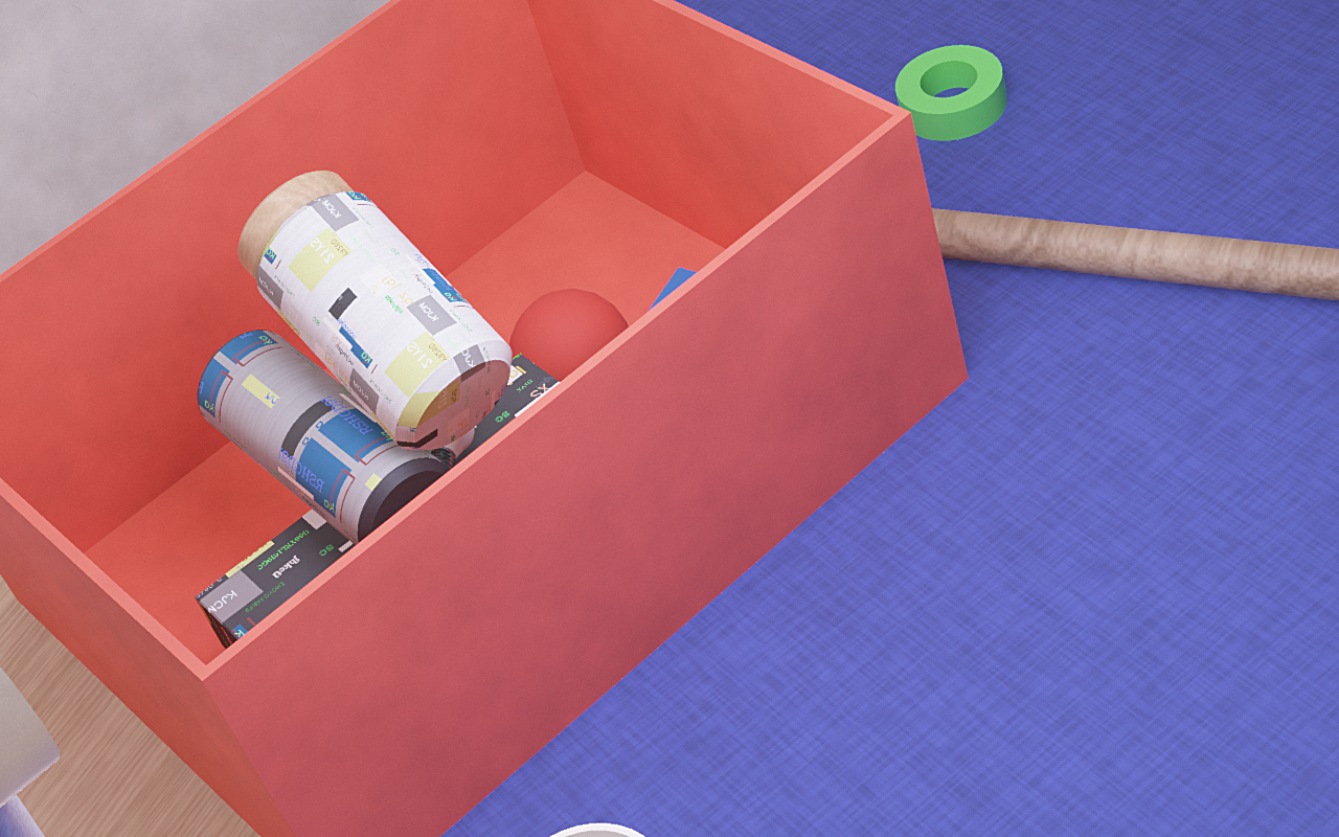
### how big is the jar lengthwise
137 mm.

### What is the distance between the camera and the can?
1090 mm.

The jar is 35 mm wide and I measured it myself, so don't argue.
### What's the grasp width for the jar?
35 mm.

